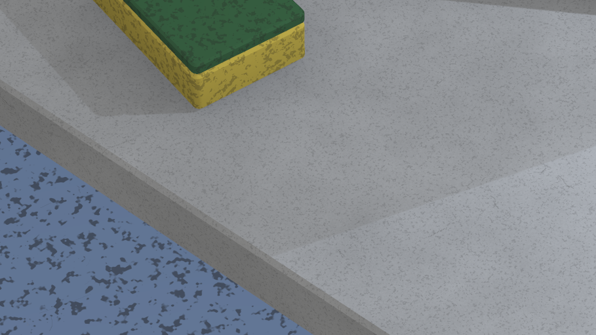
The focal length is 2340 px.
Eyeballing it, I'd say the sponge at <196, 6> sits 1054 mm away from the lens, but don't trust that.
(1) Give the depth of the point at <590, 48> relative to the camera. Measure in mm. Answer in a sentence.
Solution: The camera sees the point at <590, 48> at a depth of 994 mm.
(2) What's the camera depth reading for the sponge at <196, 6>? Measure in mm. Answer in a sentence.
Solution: The sponge at <196, 6> sits 974 mm from the camera.
